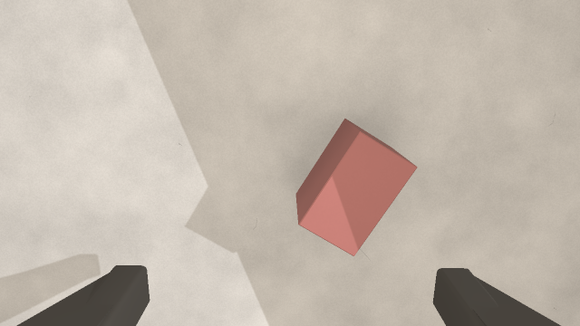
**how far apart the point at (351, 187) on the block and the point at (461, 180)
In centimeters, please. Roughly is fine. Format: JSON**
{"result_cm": 8}

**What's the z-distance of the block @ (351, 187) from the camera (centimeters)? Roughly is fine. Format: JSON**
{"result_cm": 18}

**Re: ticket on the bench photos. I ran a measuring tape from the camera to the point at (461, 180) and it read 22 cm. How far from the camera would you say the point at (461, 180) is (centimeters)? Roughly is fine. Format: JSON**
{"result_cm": 22}

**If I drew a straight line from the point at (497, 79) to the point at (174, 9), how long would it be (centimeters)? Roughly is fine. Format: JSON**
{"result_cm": 17}

